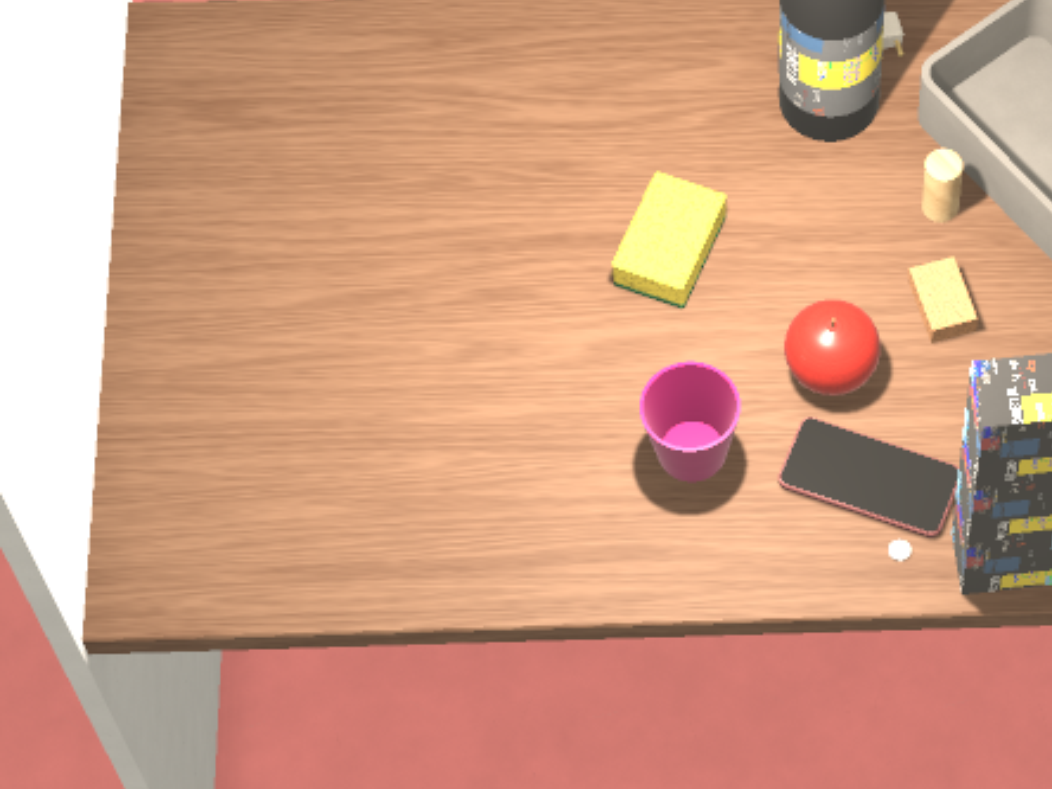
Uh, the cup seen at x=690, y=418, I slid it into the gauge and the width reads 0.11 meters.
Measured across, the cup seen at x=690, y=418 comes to 0.11 meters.
